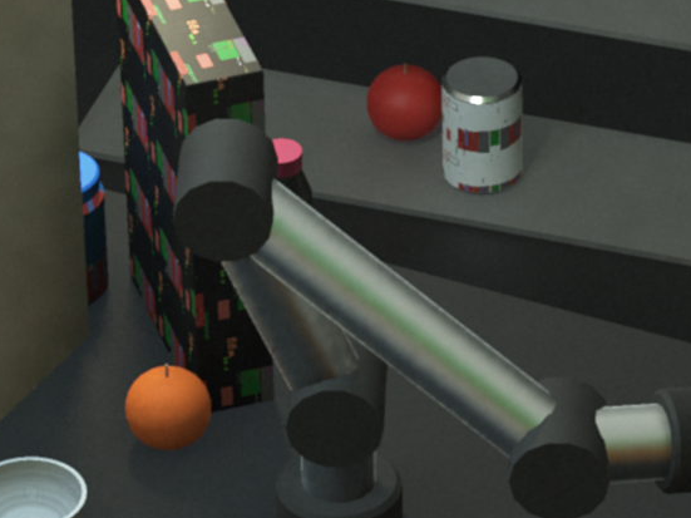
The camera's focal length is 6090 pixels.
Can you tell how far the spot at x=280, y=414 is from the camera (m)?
~4.3 meters

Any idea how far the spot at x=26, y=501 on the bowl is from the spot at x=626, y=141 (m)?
~1.62 meters

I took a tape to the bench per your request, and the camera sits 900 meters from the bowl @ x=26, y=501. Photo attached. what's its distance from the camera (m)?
That 900 meters doesn't fit this picture. I'd estimate 4.21 meters.

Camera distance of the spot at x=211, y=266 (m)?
~4.22 meters

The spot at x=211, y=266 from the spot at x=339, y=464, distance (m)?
~0.19 meters

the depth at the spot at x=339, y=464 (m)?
~4.12 meters

